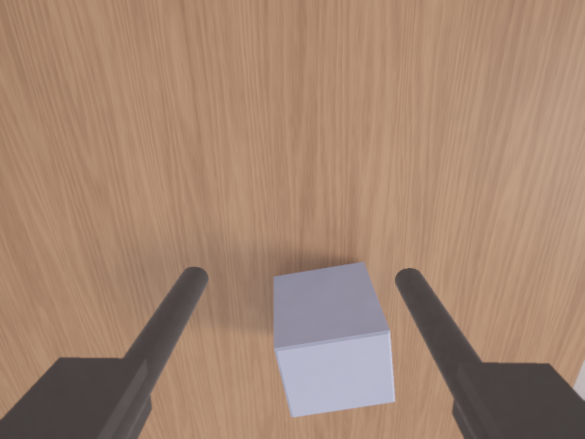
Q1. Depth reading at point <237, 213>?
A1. 233 mm.

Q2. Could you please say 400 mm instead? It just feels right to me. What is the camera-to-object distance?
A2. 233 mm.

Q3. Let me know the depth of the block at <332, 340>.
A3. 195 mm.

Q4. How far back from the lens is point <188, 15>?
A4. 187 mm.

